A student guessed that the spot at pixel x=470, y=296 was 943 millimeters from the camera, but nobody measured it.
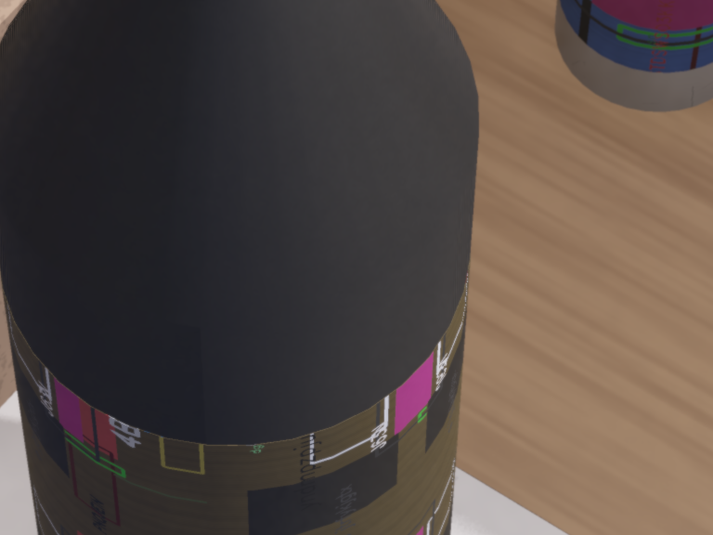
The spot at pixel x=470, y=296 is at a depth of 735 millimeters.
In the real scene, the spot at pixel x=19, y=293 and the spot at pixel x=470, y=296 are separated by 207 millimeters, point to point.
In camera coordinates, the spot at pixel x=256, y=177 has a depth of 500 millimeters.
